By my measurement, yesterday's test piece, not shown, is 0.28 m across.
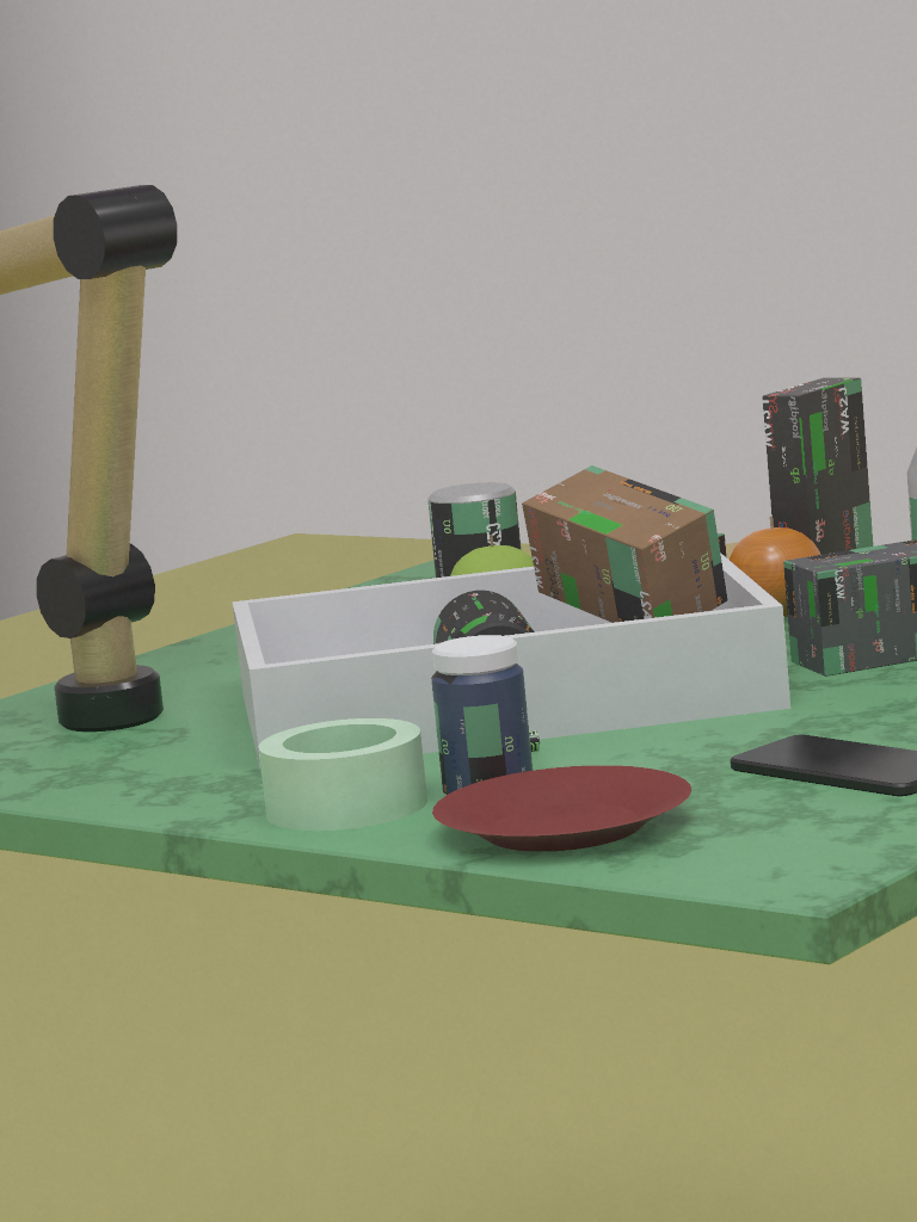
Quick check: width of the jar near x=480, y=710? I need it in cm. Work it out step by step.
Depth ~ 208.6 cm
Edge pixels: (436, 717), (525, 708)
Size in the image = sqrt((525 - 436)**2 + (717 - 708)**2) = 89 px
Focal length ~ 3180 px
Physical size = depth * size in the image / focal length = 208.6 * 89 / 3180 = 5.8 cm
